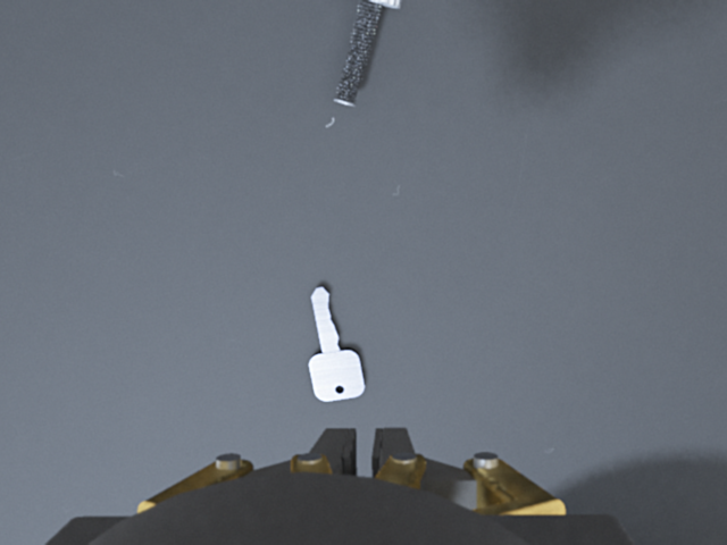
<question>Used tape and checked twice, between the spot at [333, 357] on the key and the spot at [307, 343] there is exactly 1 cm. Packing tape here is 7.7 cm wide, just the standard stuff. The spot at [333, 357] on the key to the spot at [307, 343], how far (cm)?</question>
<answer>It's 1 cm.</answer>
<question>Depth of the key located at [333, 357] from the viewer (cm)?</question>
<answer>It's 24.4 cm away.</answer>
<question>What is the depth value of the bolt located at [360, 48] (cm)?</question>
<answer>Depth: 21.1 cm.</answer>
